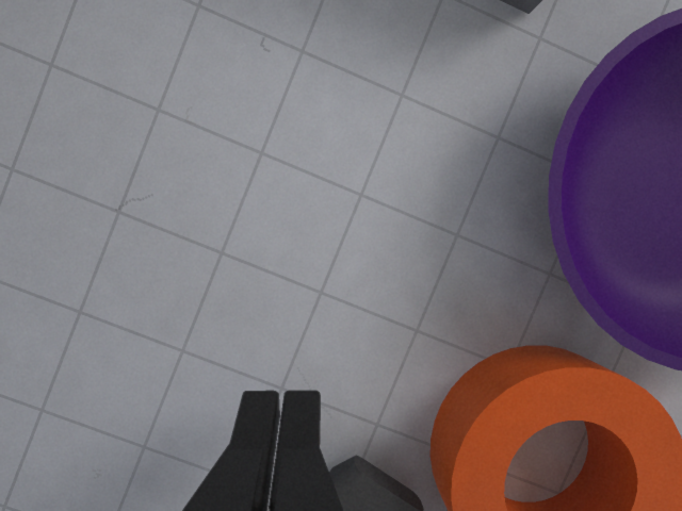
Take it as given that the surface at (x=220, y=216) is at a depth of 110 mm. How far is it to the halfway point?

It works out to 55 mm.

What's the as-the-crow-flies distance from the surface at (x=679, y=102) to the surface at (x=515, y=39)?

It comes to 44 mm.

